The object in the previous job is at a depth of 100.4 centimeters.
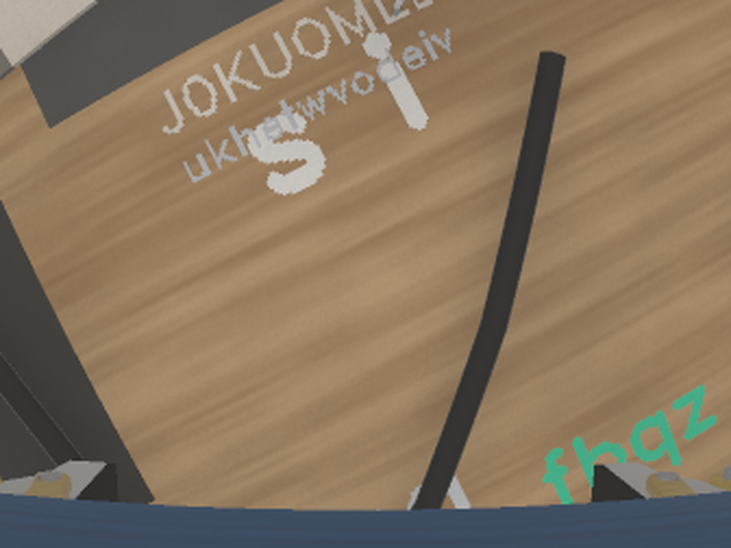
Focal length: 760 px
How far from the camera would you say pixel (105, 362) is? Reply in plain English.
About 17.4 centimeters from the camera.
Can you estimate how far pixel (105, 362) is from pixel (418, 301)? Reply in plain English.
Close to 7.6 centimeters.
